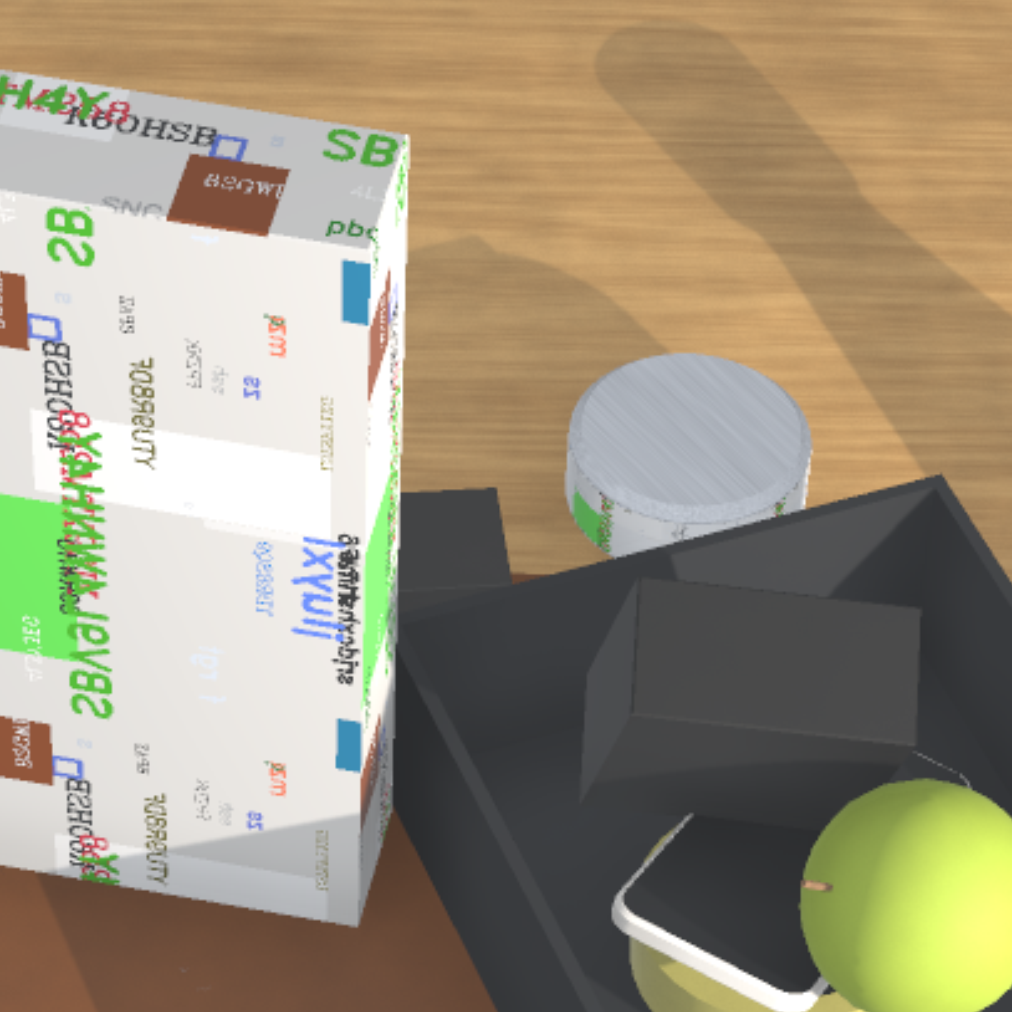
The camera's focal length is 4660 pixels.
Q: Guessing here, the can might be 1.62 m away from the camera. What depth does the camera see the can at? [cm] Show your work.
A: Physical size: about 8.6 cm
Edges: (568, 474), (801, 413)
Size in the image = sqrt((801 - 568)^2 + (474 - 413)^2) = 241 px
Depth = focal length * physical size / size in the image = 4660 * 8.6 / 241 = 166.3 cm
